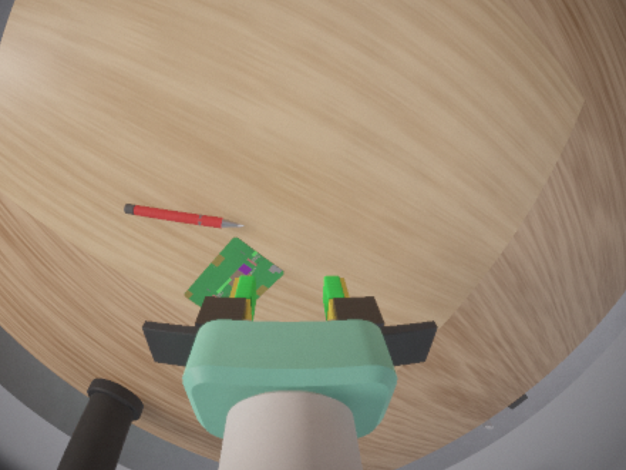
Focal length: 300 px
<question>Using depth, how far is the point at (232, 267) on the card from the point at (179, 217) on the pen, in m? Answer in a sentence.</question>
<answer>The point at (232, 267) on the card and the point at (179, 217) on the pen are 0.063 m apart.</answer>
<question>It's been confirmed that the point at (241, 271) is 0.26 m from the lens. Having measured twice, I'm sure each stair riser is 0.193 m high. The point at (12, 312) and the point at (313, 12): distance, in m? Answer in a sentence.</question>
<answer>Measured point to point, the point at (12, 312) and the point at (313, 12) are 0.544 m apart.</answer>
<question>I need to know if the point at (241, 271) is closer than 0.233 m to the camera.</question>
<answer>no</answer>
